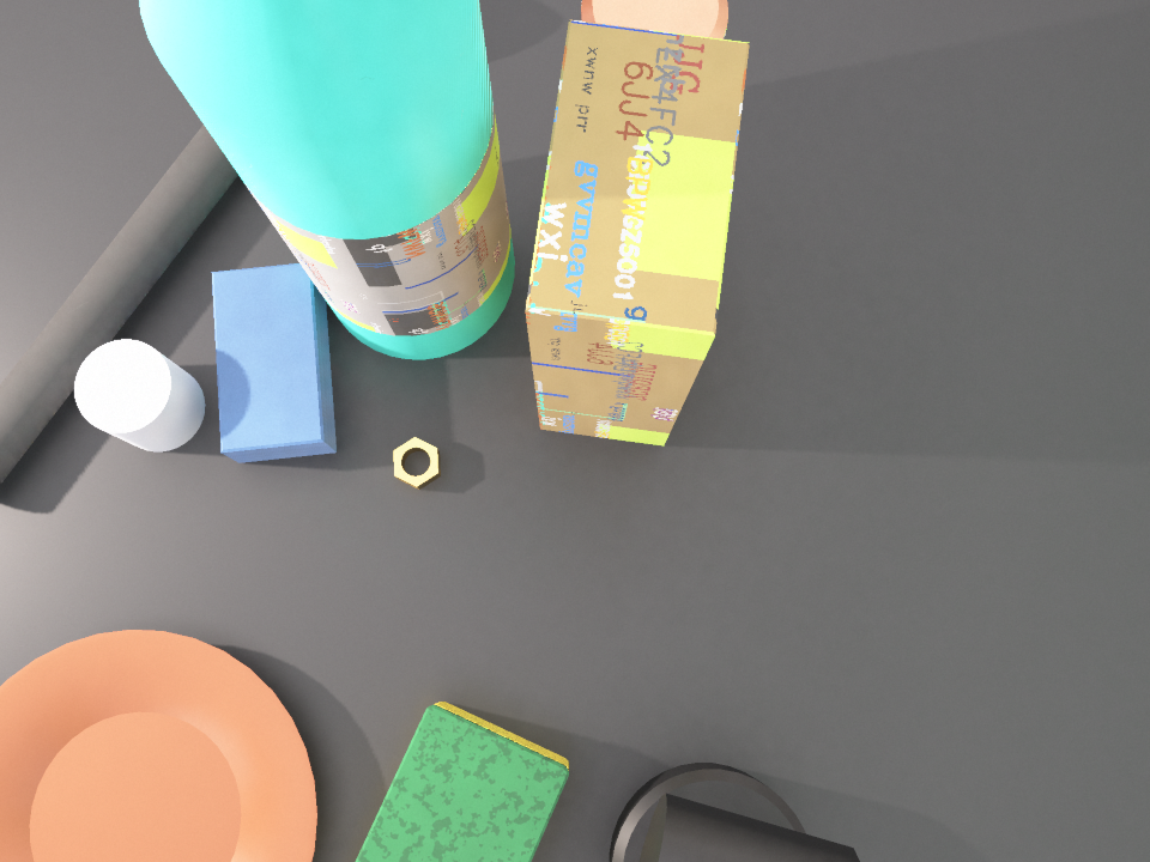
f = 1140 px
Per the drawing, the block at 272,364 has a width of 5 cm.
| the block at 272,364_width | 5 cm. |
